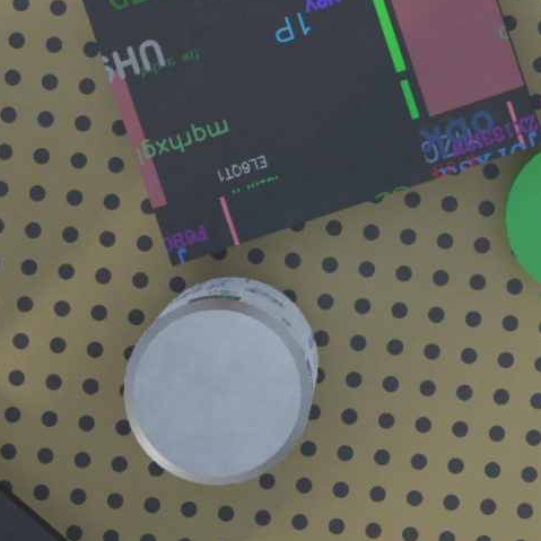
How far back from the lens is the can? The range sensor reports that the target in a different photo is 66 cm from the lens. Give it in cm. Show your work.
Physical size: about 7.3 cm
Edges: (129, 362), (312, 398)
Size in the image = sqrt((312 - 129)^2 + (398 - 362)^2) = 187 px
Focal length: about 2680 px
Depth = focal length * physical size / size in the image = 2680 * 7.3 / 187 = 104.6 cm
